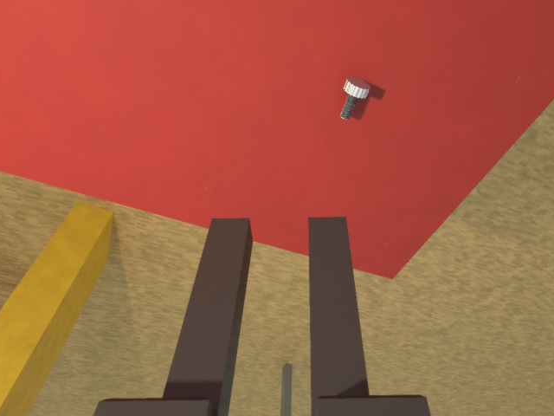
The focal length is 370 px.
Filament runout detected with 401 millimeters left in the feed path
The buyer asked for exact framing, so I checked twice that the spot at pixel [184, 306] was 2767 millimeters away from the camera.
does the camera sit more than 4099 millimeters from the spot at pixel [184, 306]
No
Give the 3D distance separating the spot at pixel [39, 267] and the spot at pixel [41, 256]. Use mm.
It comes to 65 millimeters.
